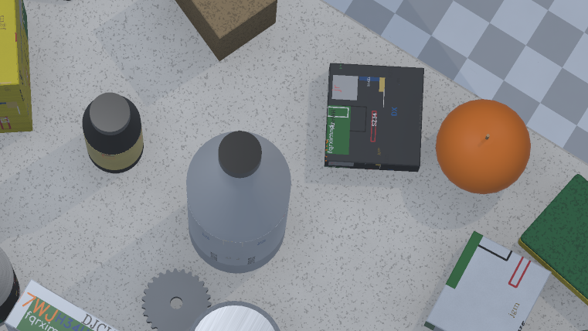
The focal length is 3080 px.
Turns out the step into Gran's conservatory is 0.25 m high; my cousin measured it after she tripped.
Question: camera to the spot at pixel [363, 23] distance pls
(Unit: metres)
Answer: 3.4 m

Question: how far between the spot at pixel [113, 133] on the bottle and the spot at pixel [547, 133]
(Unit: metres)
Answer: 1.16 m

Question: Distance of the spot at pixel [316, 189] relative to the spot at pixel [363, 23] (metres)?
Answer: 1 m

